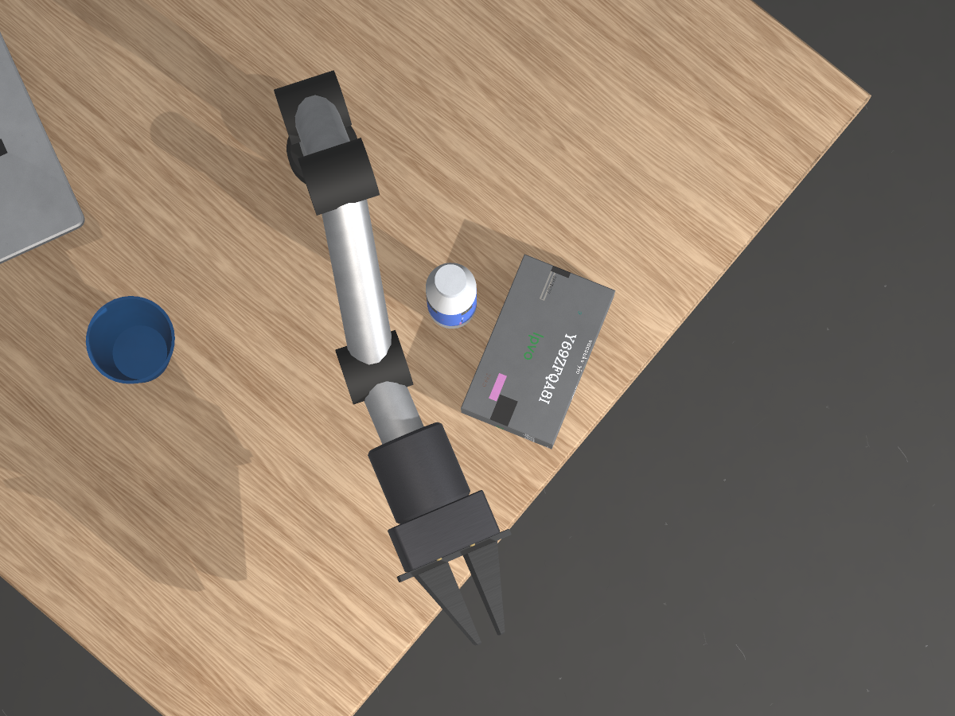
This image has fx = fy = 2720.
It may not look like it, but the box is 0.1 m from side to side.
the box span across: 0.1 m
